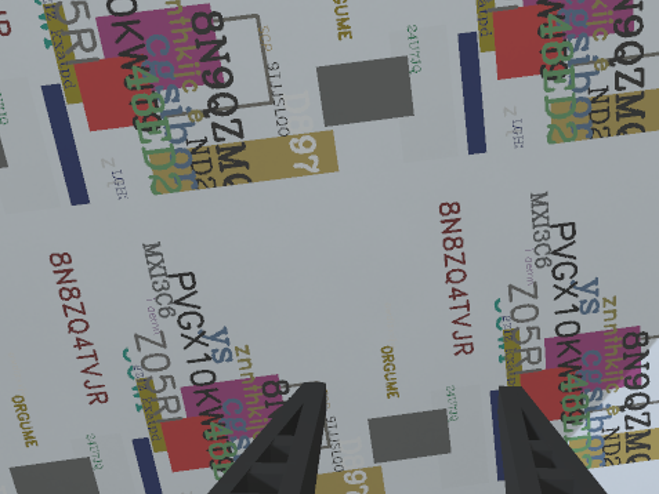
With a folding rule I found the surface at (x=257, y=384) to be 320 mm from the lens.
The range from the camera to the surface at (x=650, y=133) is 291 mm.
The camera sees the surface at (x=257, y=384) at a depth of 320 mm.
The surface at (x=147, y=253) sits 303 mm from the camera.
